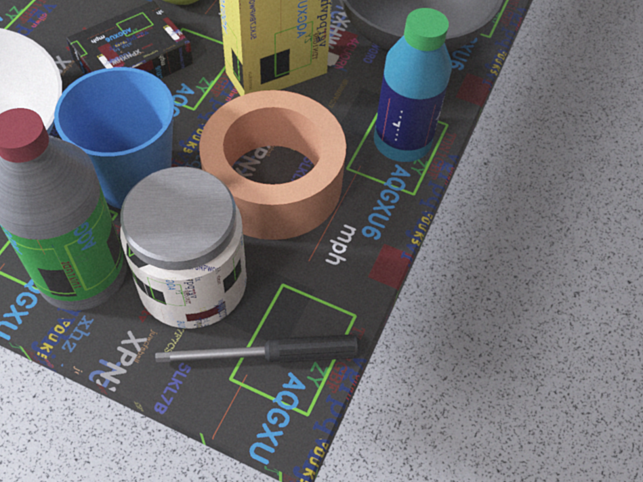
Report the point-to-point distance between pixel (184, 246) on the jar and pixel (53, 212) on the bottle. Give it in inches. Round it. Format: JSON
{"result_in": 3}
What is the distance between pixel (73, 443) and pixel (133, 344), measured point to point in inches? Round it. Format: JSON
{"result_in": 31}
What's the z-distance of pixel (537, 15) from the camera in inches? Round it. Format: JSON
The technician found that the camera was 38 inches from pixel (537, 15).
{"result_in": 38}
